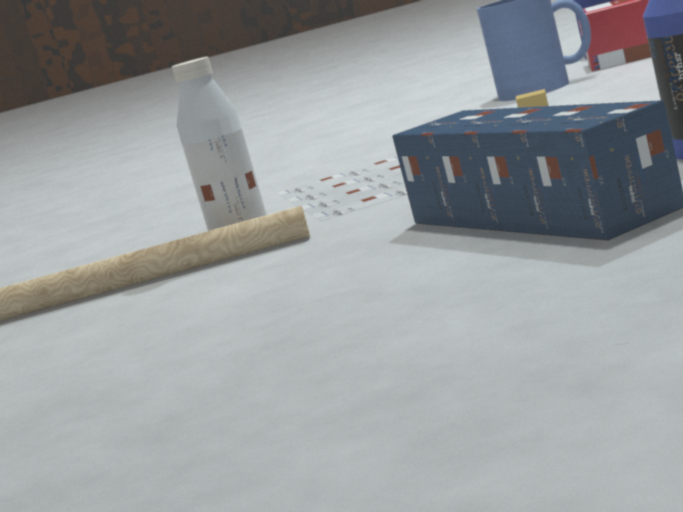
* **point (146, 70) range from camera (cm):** 442.9
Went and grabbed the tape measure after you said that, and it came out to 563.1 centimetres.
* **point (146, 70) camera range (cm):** 563.1
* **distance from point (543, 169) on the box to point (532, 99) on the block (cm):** 70.2
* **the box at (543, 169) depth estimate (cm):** 102.9
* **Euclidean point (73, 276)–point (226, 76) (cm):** 284.4
